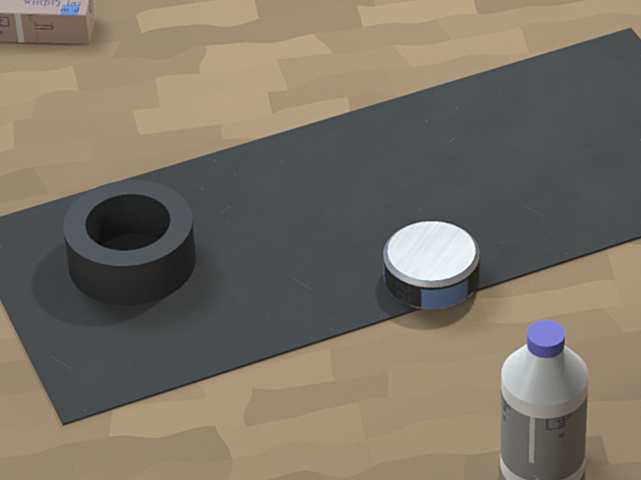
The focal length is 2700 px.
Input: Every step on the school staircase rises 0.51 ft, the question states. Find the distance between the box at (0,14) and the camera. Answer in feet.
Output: 8.7 ft
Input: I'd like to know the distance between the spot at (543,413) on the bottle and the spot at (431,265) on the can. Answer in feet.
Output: 0.9 ft
